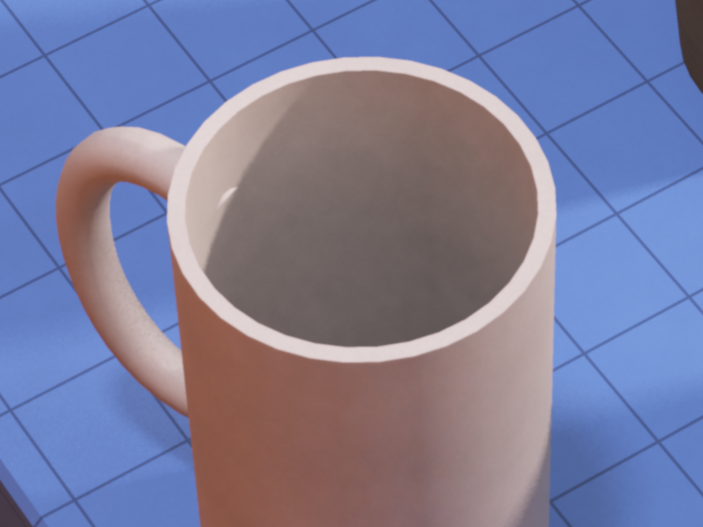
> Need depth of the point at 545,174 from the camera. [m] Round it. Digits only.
0.64
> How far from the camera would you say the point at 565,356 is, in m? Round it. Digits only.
0.76
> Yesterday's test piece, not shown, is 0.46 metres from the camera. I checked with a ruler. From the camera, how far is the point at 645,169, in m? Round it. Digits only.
0.79
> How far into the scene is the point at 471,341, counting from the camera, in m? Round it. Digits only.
0.62
